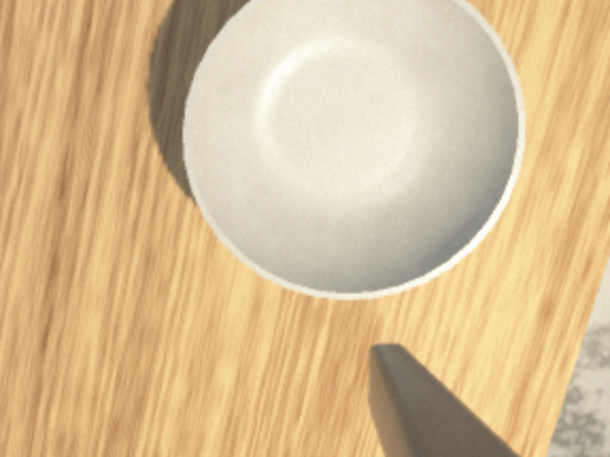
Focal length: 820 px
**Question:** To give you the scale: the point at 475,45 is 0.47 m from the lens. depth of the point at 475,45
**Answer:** In camera coordinates, the point at 475,45 has a depth of 0.47 m.

